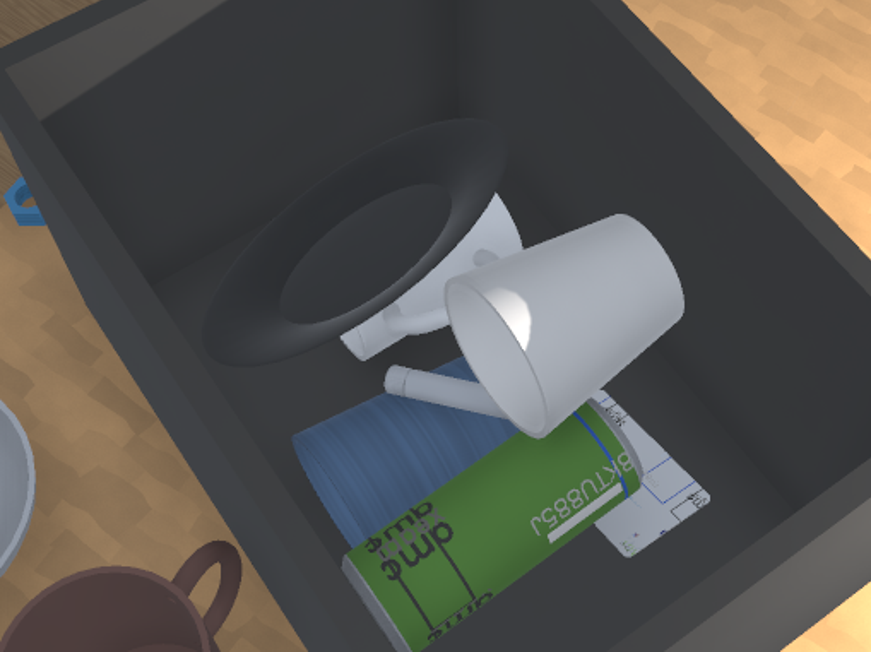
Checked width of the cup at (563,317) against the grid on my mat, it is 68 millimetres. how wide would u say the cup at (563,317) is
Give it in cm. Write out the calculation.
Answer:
Physical size ≈ 6.8 cm (given)
So the width is 6.8 cm.
